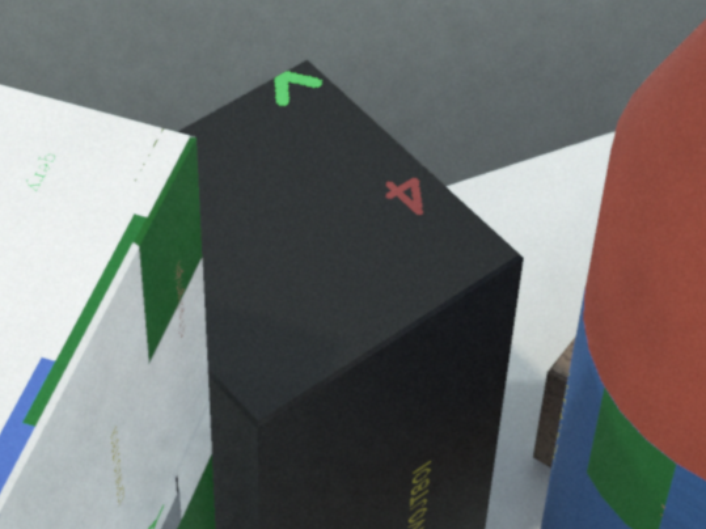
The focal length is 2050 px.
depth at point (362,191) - 412 mm
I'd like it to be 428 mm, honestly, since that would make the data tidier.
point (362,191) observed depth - 412 mm
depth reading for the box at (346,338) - 389 mm
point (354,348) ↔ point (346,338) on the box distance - 3 mm
